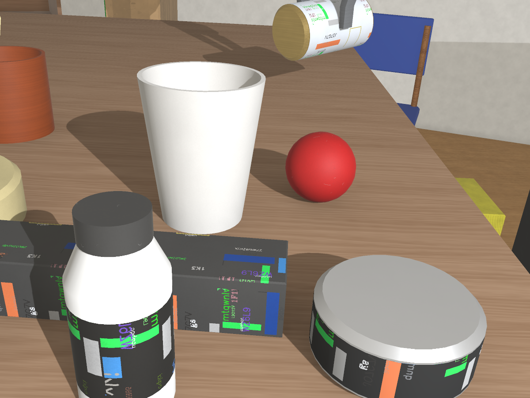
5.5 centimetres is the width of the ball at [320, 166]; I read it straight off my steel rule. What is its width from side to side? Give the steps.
True span ≈ 5.5 cm (given)
There's nothing to calculate: the width is 5.5 cm.
